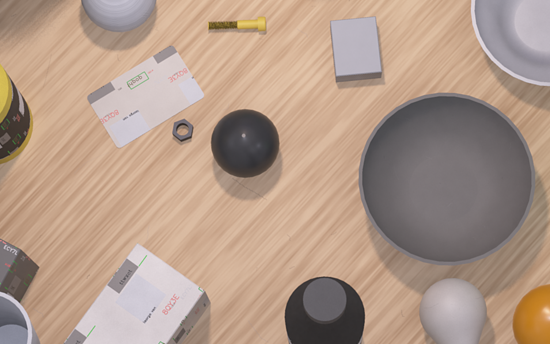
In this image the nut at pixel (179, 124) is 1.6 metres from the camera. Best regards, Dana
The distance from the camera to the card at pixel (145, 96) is 1.6 metres.
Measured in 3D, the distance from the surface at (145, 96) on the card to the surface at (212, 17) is 0.1 metres.
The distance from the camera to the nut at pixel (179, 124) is 1.6 metres.
